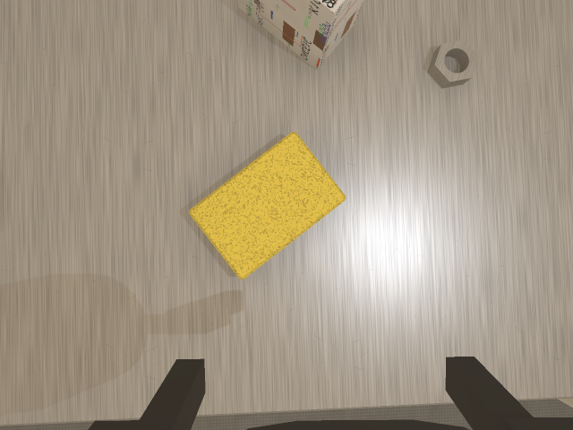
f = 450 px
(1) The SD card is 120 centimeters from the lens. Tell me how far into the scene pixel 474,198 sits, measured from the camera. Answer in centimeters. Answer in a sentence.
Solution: The distance from the camera to pixel 474,198 is 38 centimeters.
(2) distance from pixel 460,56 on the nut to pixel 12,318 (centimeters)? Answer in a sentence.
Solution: From pixel 460,56 on the nut to pixel 12,318 it is 42.3 centimeters.
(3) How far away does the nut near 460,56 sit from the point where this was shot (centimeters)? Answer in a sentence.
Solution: The nut near 460,56 is at a depth of 37.7 centimeters.
